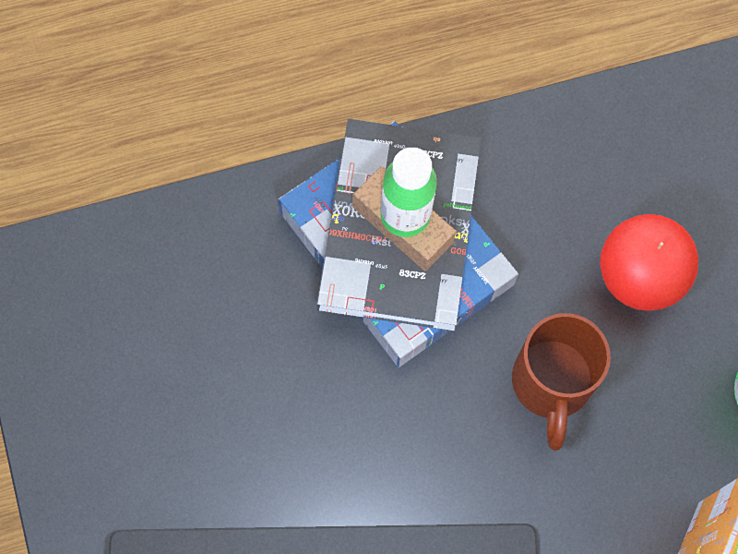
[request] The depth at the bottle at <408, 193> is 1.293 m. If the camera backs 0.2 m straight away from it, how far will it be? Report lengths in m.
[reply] 1.493 m.
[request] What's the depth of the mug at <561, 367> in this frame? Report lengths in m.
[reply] About 1.449 m.
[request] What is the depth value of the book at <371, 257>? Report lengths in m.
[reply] About 1.42 m.
